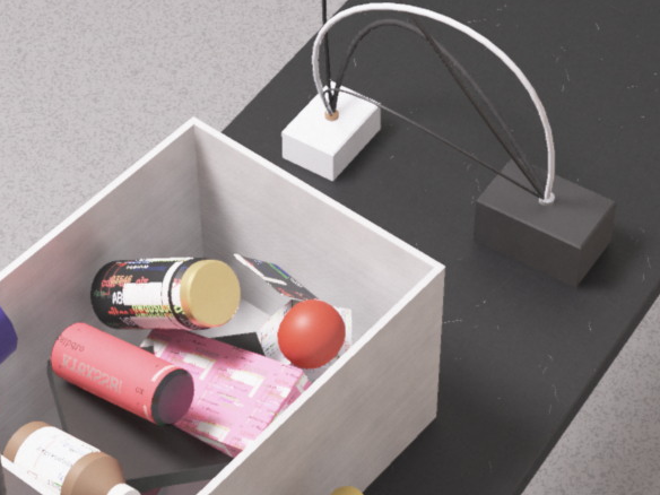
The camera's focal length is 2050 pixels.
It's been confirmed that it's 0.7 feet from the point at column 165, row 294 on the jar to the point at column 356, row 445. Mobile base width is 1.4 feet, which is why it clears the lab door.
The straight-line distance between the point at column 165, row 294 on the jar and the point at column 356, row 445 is 0.7 feet.
